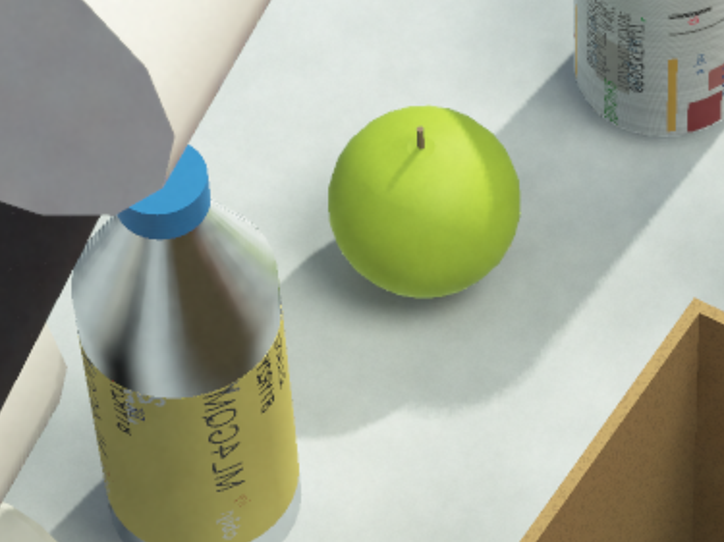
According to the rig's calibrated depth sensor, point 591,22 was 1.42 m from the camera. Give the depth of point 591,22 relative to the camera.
1.42 m
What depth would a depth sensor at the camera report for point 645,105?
approx. 1.44 m
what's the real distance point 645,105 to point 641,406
approx. 0.26 m
